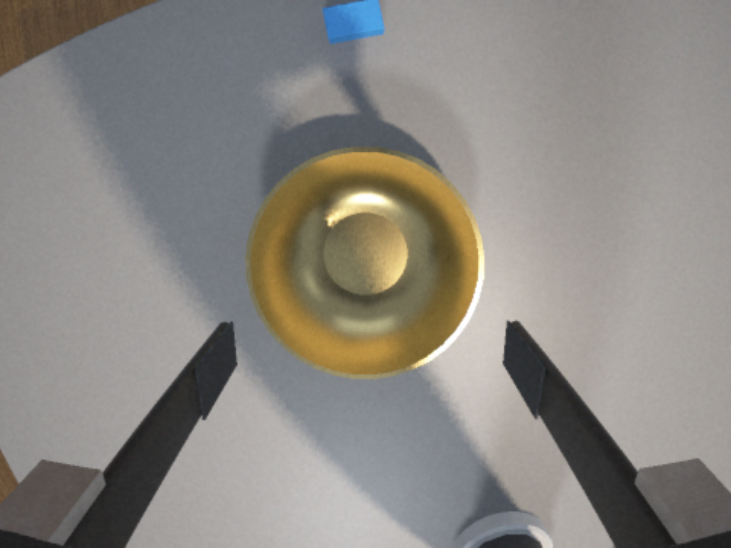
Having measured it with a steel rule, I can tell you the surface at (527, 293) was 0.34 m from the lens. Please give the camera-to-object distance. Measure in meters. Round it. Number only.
0.34
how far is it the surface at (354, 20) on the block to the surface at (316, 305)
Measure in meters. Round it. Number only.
0.19
